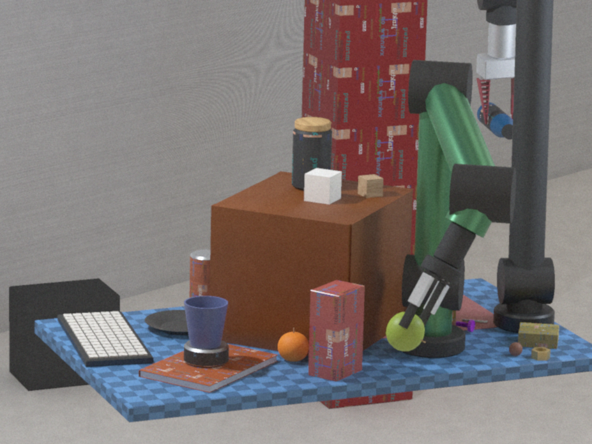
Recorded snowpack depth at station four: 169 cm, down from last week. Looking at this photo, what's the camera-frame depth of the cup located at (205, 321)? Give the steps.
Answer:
Actual size ≈ 6.9 cm
Edge pixels: (187, 322), (224, 322)
Size in the image = 224 - 187 = 37 px
Focal length ≈ 2730 px
Depth = focal length · actual size / size in the image = 2730 · 6.9 / 37 = 509.1 cm
